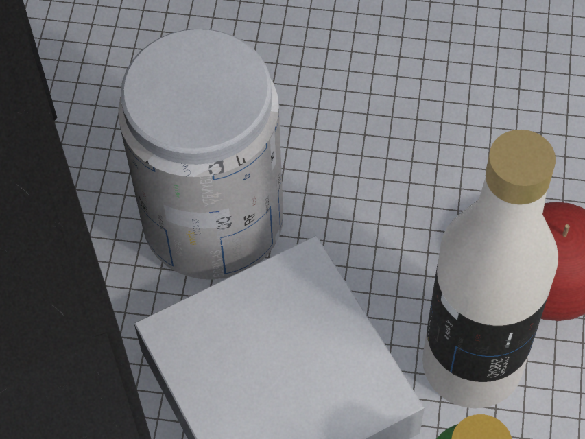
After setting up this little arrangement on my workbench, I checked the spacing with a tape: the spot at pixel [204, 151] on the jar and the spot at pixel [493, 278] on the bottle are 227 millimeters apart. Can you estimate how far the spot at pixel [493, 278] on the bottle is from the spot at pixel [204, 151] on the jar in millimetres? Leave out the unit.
227
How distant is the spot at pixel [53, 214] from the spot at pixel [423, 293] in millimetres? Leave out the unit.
475
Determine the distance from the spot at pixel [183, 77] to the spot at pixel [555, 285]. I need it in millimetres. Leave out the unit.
330
